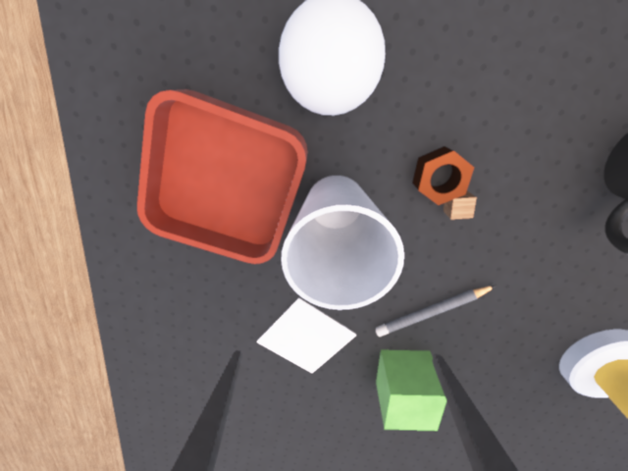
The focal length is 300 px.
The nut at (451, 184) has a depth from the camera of 25 cm.
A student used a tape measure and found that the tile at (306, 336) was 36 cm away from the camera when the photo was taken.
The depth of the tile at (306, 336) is 36 cm.
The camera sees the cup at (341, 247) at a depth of 27 cm.
